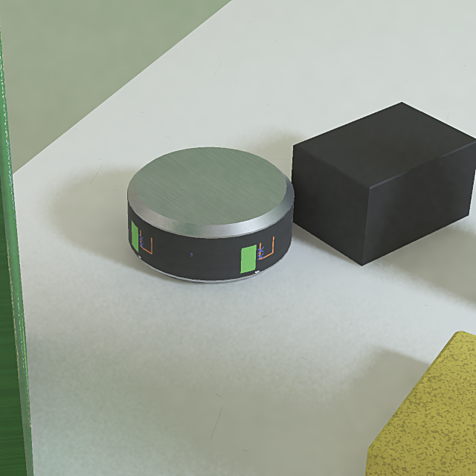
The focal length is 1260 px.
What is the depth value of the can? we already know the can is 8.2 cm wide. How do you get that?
True size ≈ 8.2 cm (your figure)
Edge pixels: (128, 215), (292, 215)
Apparent size = 292 - 128 = 164 px
Distance from the camera = focal length * true size / apparent size = 1260 * 8.2 / 164 = 63.0 cm
